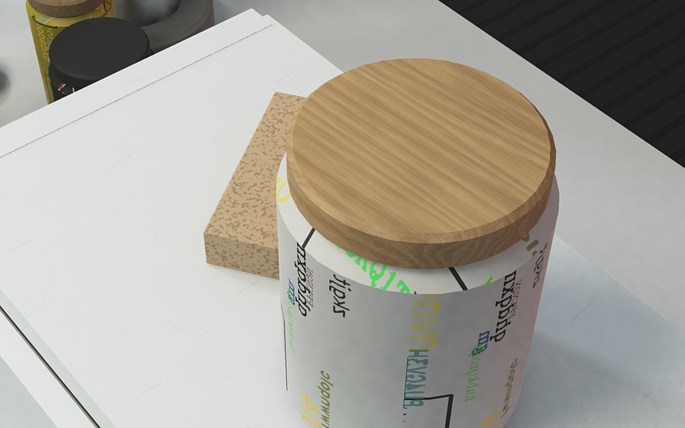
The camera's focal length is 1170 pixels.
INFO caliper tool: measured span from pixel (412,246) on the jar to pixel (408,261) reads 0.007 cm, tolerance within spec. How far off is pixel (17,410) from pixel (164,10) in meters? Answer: 0.632 metres
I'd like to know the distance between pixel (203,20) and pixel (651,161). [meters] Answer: 0.425 metres
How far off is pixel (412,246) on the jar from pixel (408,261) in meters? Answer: It looks closer to 0.007 metres, so I'd double-check that 0.007 cm.
